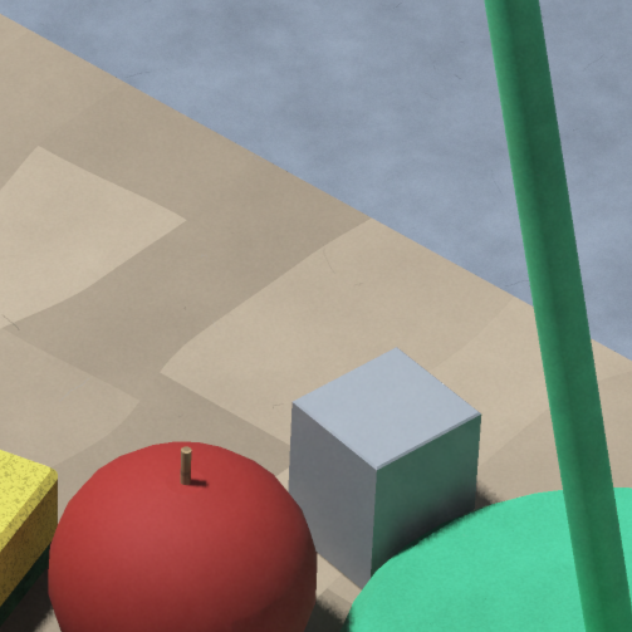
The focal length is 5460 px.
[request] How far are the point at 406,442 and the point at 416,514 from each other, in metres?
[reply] 0.02 metres
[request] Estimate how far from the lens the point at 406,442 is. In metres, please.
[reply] 1.35 metres
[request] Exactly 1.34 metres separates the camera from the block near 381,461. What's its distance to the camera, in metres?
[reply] 1.34 metres
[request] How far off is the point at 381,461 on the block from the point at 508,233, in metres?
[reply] 1.45 metres
